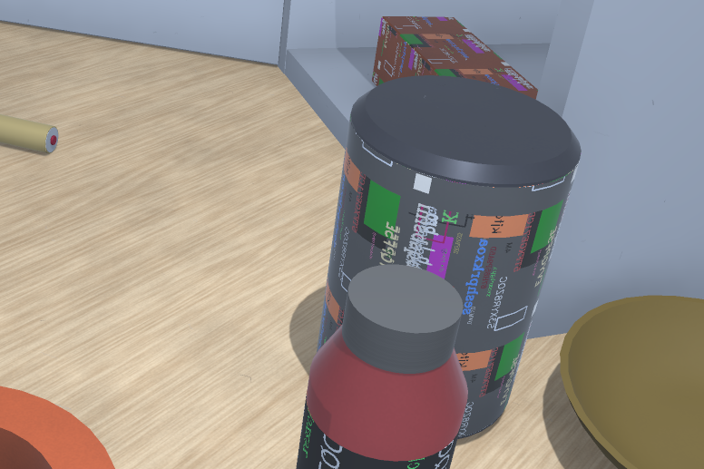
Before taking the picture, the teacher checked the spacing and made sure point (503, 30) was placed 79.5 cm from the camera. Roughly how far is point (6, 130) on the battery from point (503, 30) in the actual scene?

About 42.9 cm.

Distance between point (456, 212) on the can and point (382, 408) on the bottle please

About 8.3 cm.

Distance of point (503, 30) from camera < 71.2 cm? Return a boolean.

False

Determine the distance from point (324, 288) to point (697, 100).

About 20.6 cm.

